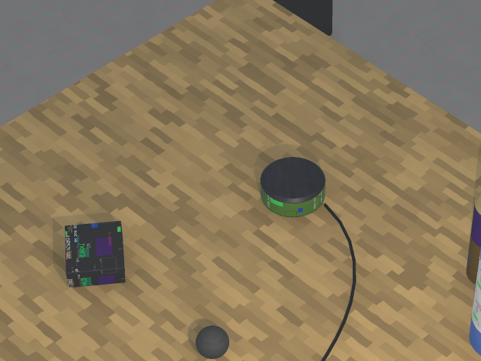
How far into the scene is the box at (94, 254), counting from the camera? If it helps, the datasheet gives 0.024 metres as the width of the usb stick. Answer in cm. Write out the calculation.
Actual span ≈ 6.9 cm
Opposite edges: (66, 256), (123, 251)
Span in the image = √((123 − 66)² + (256 − 251)²) = 57 px
Focal length ≈ 1460 px
Depth = focal length × actual span ÷ span in the image = 1460 × 6.9 ÷ 57 = 176.7 cm
